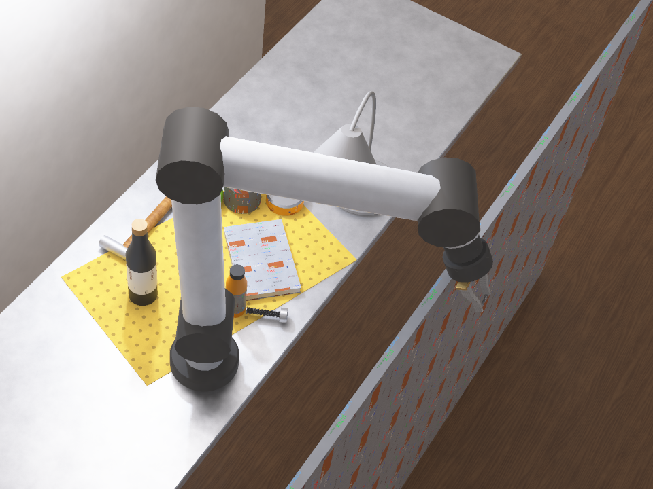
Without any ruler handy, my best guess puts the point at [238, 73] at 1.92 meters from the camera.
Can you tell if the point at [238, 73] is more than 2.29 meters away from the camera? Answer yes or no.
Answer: Yes.
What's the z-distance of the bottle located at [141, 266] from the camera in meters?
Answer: 2.25 meters.
